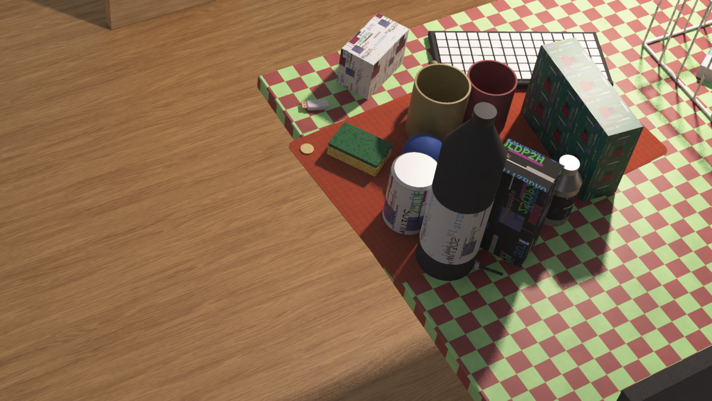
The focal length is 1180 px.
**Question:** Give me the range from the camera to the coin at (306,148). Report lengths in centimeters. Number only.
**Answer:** 185

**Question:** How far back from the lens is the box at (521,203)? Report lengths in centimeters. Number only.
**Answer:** 165

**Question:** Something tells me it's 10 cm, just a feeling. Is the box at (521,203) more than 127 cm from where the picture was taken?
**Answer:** Yes.

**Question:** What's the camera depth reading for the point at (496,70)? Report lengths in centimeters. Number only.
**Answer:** 189

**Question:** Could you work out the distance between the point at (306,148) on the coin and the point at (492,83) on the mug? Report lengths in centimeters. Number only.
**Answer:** 33

